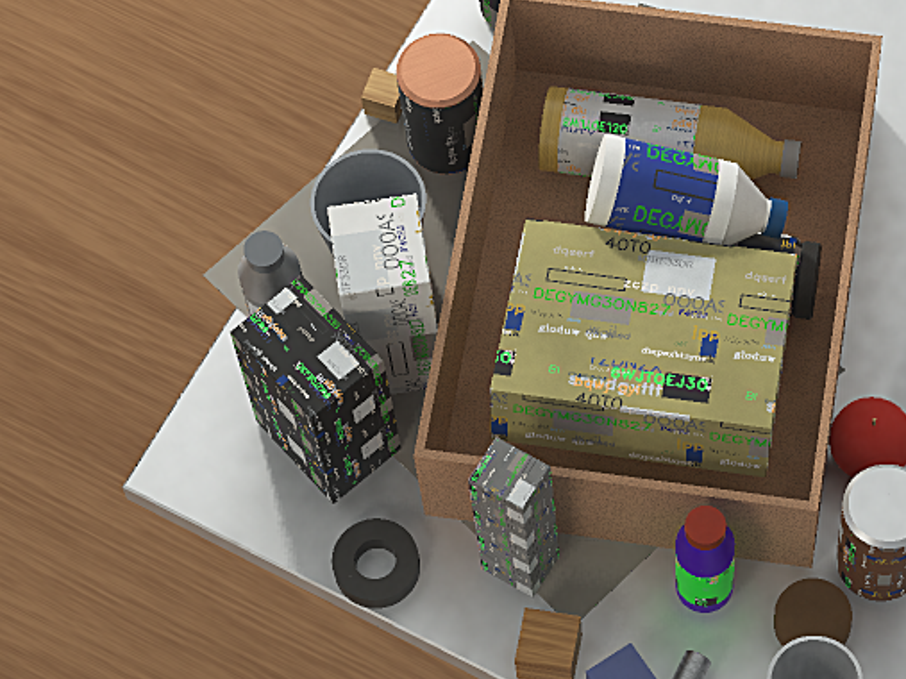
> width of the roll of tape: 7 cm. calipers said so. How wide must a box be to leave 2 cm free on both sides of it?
11 cm
